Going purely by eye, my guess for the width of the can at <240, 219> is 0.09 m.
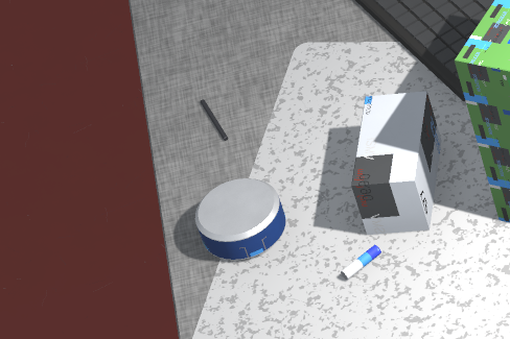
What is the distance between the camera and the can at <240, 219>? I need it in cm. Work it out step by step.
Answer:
Physical span ≈ 8.3 cm
Edge pixels: (200, 232), (281, 205)
Apparent span = √((281 - 200)² + (232 - 205)²) = 85 px
Focal length ≈ 3220 px
Depth = focal length × physical span / apparent span = 3220 × 8.3 / 85 = 314.4 cm
